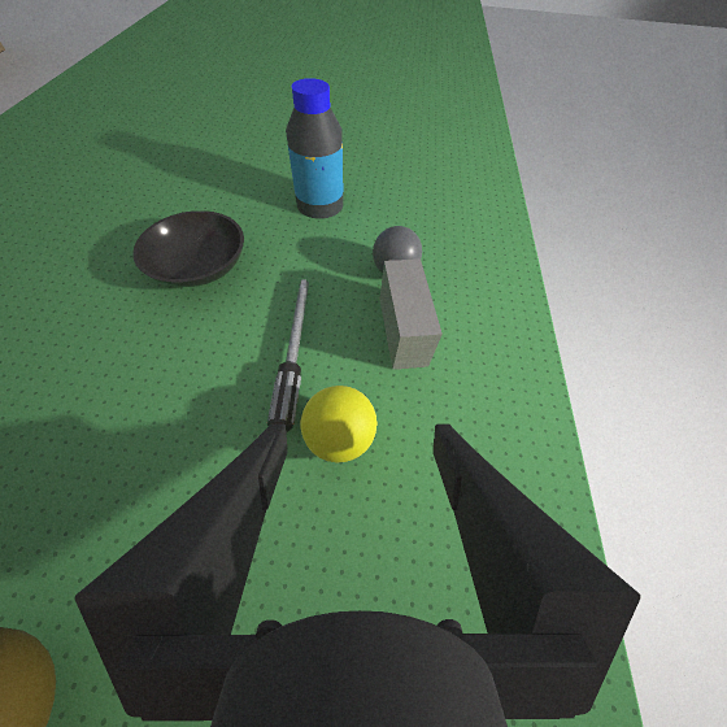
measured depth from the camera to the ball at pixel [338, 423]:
17.7 centimeters.
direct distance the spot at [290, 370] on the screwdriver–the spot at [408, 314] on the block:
9 centimeters.
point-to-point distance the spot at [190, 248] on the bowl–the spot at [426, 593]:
32.6 centimeters.
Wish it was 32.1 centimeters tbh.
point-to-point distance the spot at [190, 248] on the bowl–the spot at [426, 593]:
32.6 centimeters.
